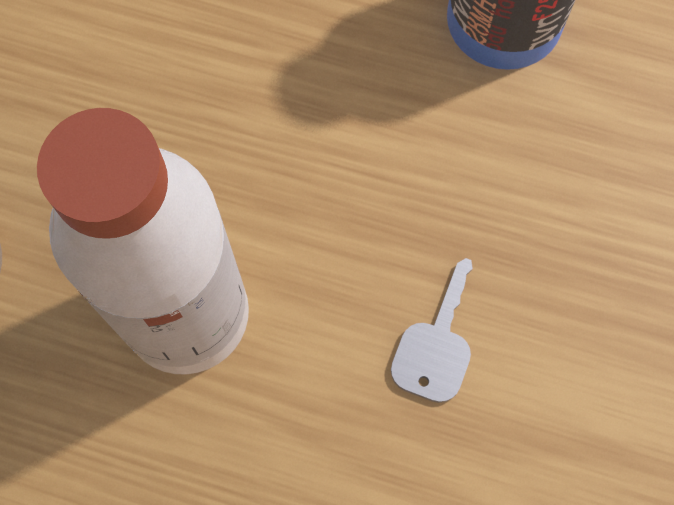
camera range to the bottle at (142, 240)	272 millimetres.
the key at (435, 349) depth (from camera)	390 millimetres.
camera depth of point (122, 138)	258 millimetres.
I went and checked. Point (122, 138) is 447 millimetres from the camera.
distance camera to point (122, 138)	447 millimetres.
